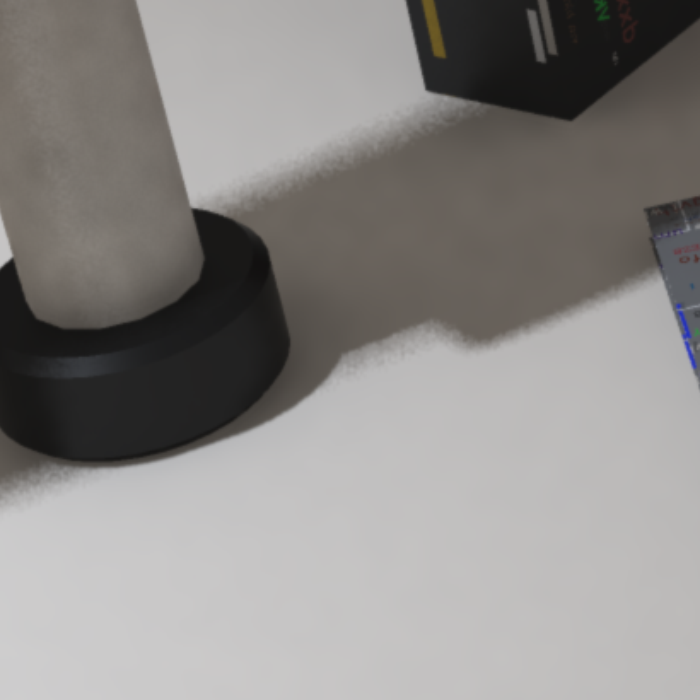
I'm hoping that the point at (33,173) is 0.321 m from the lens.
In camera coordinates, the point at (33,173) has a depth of 0.964 m.
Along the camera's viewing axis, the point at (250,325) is 0.99 m out.
